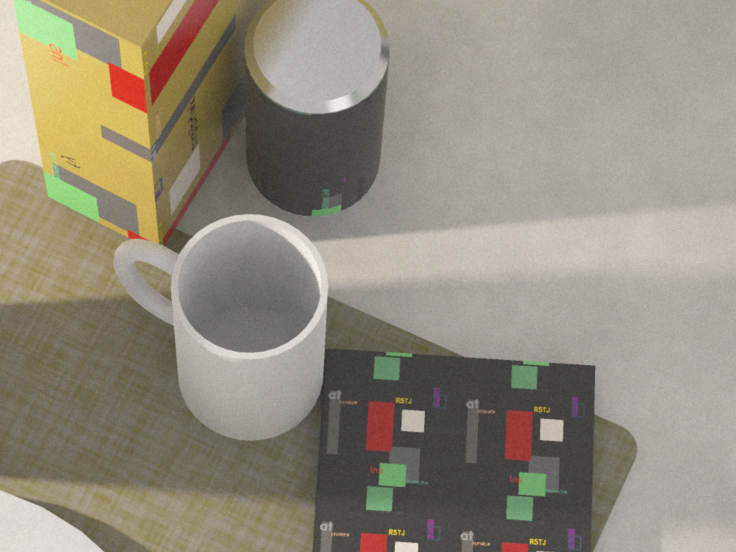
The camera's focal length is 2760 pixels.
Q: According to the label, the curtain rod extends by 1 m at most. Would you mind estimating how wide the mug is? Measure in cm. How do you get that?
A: Distance from the camera ≈ 123.4 cm
Edge pixels: (176, 352), (325, 271)
Size in pixels = √((325 - 176)² + (352 - 271)²) = 170 px
Physical size = distance from the camera × size in pixels / focal length = 123.4 × 170 / 2760 = 7.6 cm
